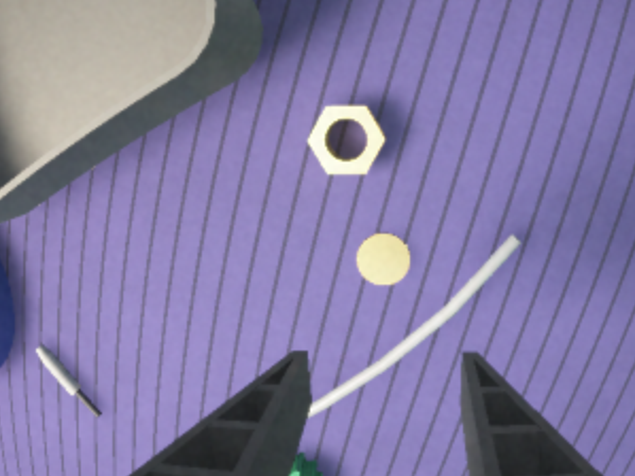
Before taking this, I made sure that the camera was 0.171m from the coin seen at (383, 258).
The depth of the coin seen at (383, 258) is 0.171m.
